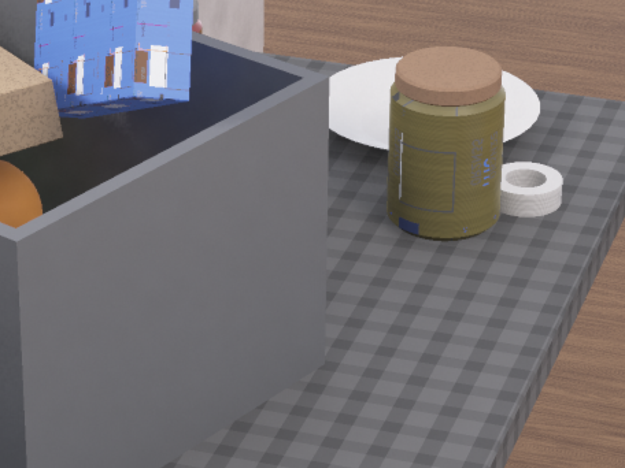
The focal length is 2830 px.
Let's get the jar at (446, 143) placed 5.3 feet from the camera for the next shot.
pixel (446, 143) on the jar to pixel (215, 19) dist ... 4.1 feet
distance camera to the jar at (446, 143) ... 6.9 feet
